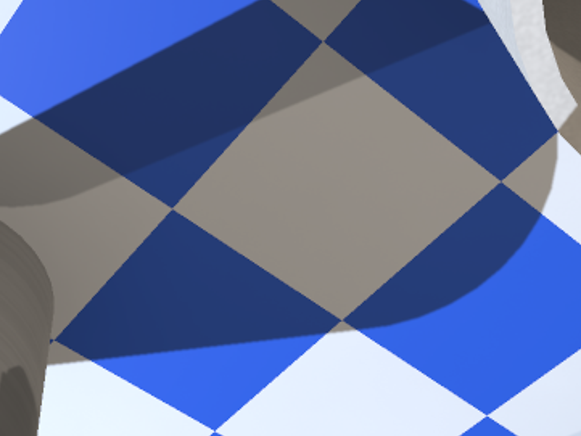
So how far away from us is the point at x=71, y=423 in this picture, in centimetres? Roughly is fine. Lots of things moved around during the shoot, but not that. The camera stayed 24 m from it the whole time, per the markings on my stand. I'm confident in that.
That 24 m doesn't fit this picture. I'd estimate 24 cm.
